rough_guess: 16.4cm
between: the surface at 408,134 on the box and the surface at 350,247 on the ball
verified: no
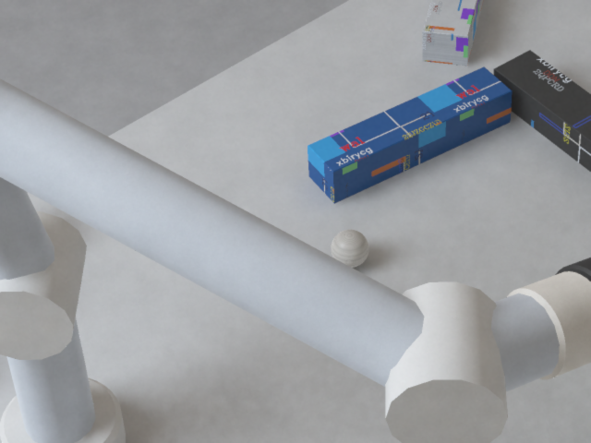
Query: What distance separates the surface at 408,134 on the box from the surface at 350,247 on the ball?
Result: 14.4cm
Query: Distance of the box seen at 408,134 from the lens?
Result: 155.3cm
